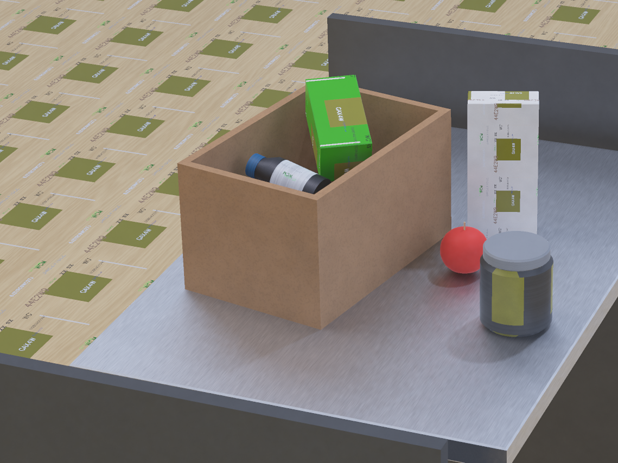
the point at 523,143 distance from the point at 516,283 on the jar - 0.3 meters
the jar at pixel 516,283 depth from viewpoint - 2.7 meters
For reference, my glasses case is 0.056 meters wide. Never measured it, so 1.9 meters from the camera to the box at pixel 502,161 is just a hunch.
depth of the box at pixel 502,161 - 2.9 meters
